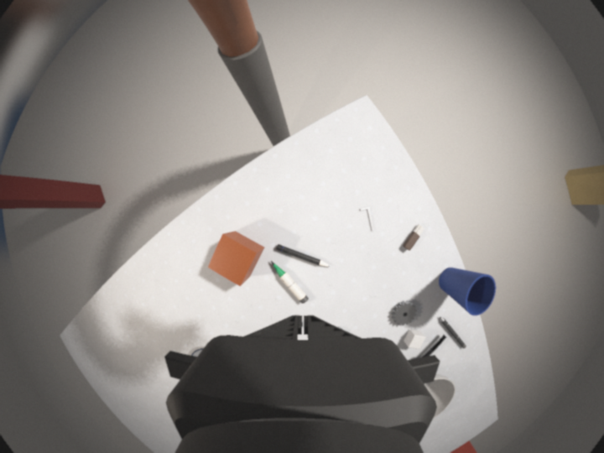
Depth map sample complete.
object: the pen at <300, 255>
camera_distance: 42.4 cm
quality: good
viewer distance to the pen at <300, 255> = 42.4 cm.
